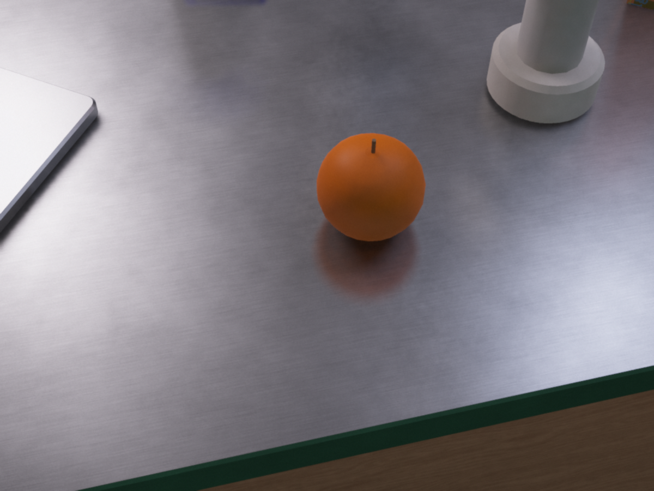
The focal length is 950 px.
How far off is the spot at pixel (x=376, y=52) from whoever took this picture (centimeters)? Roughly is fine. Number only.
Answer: 72
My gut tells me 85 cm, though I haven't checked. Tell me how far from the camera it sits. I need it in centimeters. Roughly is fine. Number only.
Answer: 72
